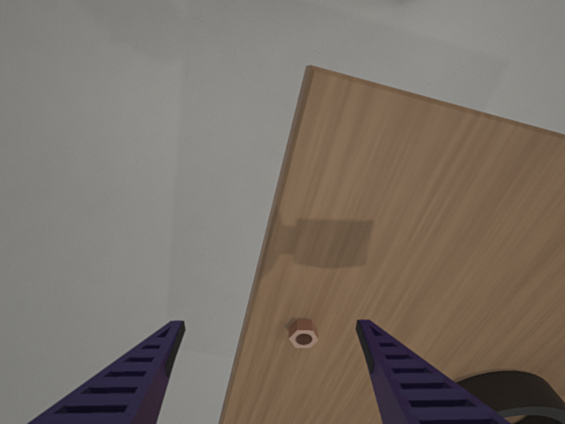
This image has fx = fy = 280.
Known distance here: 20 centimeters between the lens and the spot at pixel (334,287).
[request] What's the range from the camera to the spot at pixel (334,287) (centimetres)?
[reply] 20 centimeters
